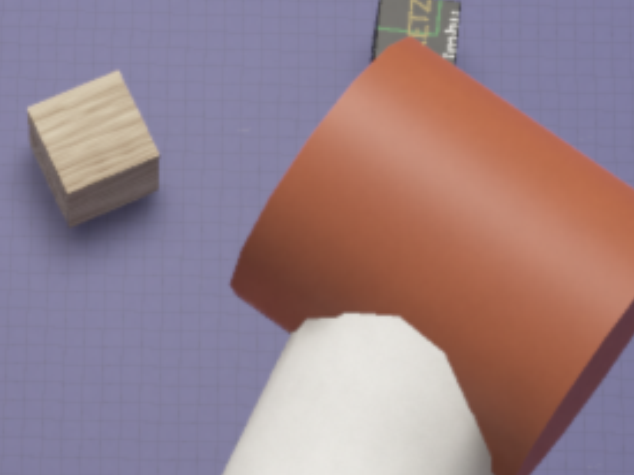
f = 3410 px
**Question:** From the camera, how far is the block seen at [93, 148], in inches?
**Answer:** 57.6 inches.

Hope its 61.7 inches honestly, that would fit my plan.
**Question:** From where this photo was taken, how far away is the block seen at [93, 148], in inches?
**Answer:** 57.6 inches.

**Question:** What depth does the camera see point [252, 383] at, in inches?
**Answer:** 58.1 inches.

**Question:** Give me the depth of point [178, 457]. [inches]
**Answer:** 57.6 inches.

